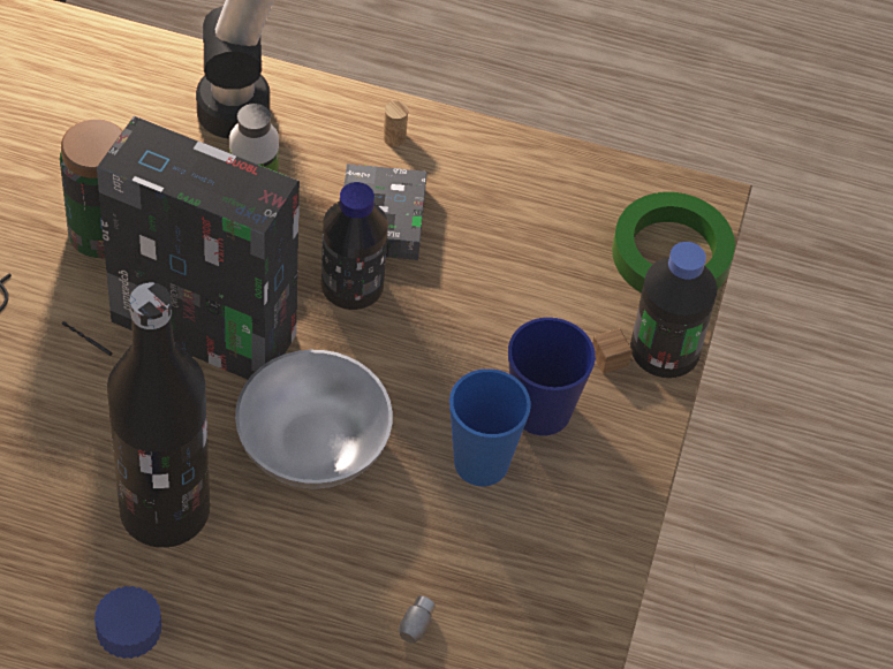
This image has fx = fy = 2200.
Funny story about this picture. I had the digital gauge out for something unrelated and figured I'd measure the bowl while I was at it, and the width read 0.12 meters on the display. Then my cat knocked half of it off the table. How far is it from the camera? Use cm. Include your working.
True span ≈ 12.0 cm (as stated)
Endpoints: (235, 419), (391, 419)
Apparent span = 391 − 235 = 156 px
Distance from the camera = focal length × true span ÷ apparent span = 2200 × 12.0 ÷ 156 = 169.2 cm
